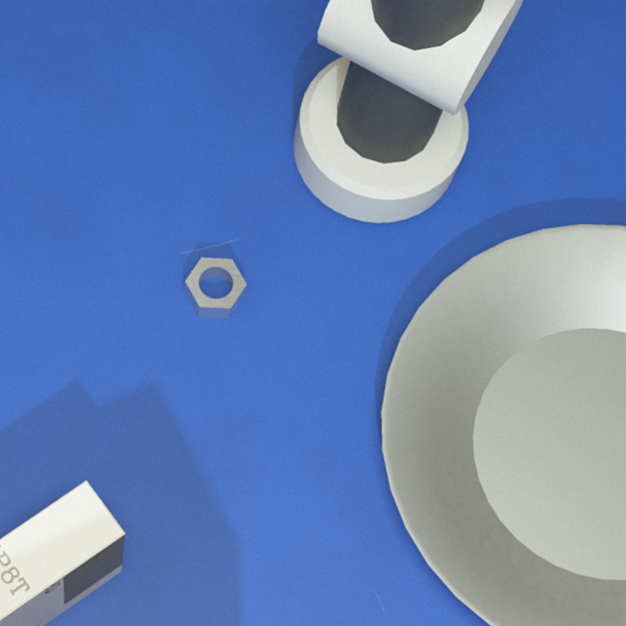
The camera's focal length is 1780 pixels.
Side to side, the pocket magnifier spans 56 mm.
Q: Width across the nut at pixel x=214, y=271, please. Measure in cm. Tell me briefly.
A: My estimate is 2.9 centimeters.
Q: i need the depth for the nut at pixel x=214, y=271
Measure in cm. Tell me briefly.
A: Around 86.7 centimeters.
